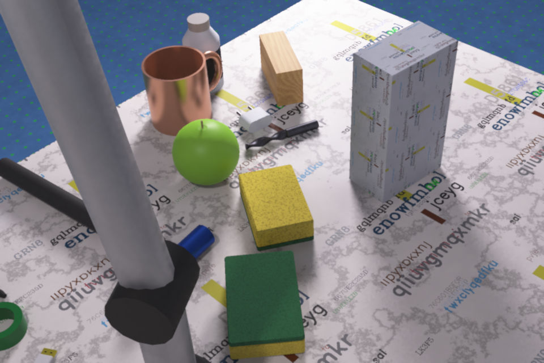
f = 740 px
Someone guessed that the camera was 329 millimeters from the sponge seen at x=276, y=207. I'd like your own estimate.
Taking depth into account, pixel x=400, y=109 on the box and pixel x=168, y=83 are 307 millimeters apart.
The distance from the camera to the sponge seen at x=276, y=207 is 841 millimeters.
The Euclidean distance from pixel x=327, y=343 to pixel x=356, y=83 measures 282 millimeters.
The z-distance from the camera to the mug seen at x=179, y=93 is 952 millimeters.
